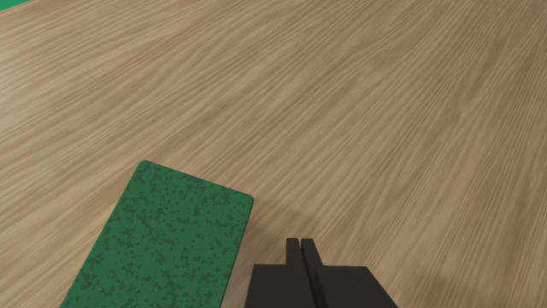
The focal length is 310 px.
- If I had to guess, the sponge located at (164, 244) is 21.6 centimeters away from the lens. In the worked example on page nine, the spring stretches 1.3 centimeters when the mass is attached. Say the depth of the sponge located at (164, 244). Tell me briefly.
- Looks like 16.6 centimeters.
